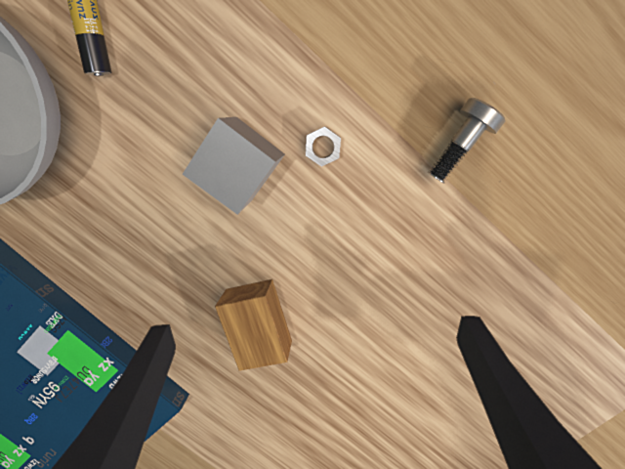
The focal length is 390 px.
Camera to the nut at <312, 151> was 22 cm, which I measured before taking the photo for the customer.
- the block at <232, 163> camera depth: 20 cm
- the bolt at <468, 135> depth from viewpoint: 20.5 cm
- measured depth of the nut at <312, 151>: 22 cm
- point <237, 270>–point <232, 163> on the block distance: 8.4 cm
